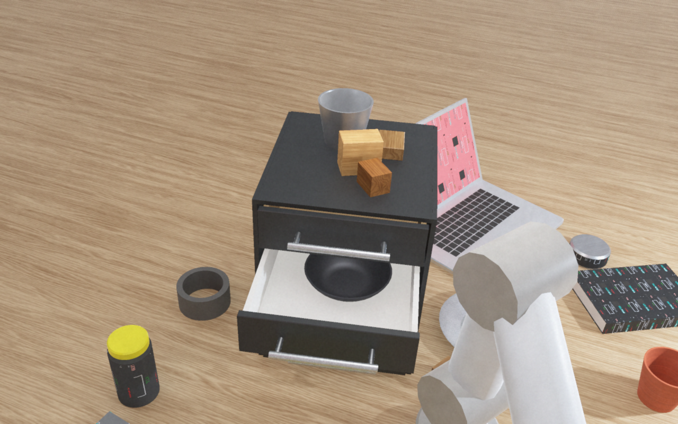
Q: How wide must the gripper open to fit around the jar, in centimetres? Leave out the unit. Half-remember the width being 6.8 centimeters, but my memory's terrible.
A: 6.4
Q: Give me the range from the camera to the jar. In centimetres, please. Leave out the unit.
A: 96.3
